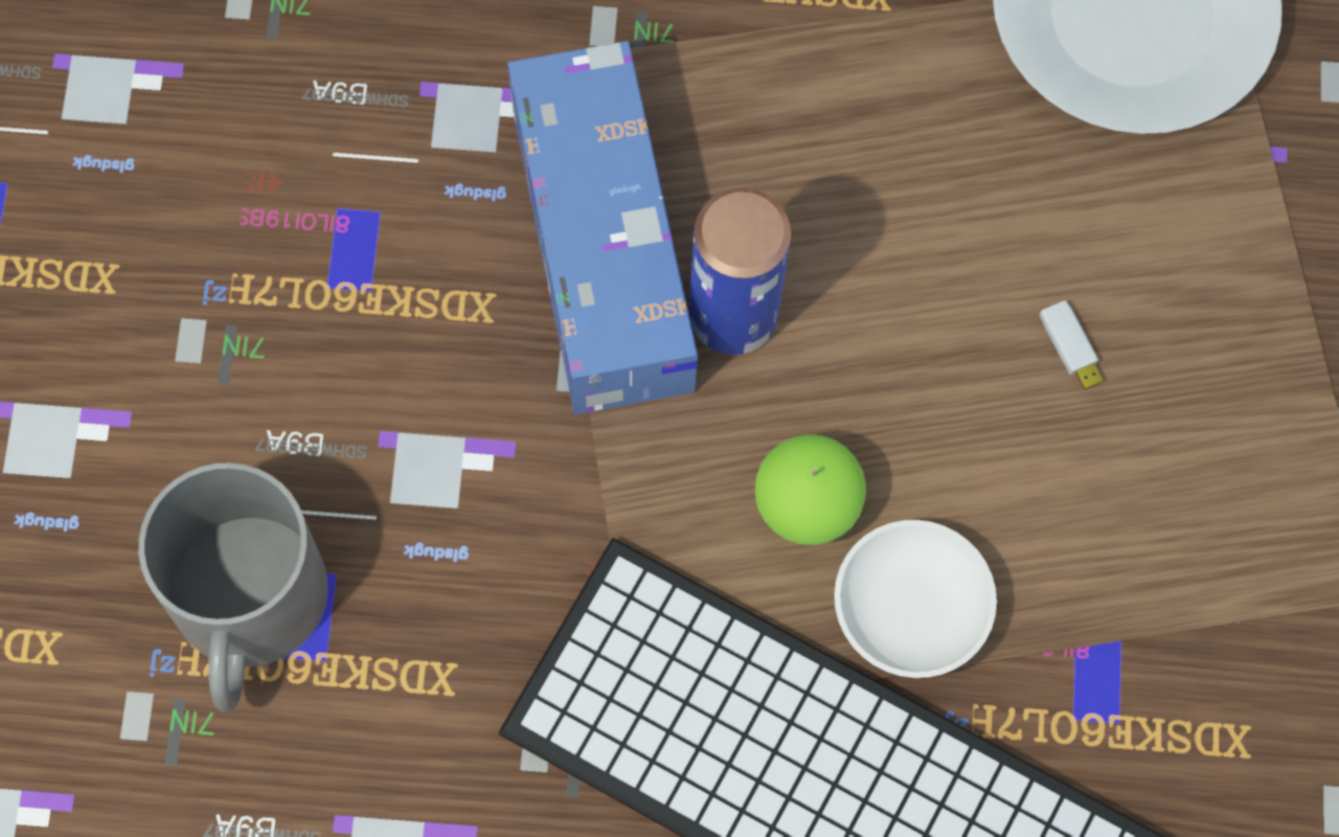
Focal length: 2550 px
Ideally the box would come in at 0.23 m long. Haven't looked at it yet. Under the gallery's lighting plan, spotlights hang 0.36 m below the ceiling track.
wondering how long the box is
Probably 0.21 m.

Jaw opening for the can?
0.05 m wide.

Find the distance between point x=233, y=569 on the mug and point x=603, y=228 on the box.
approx 0.29 m

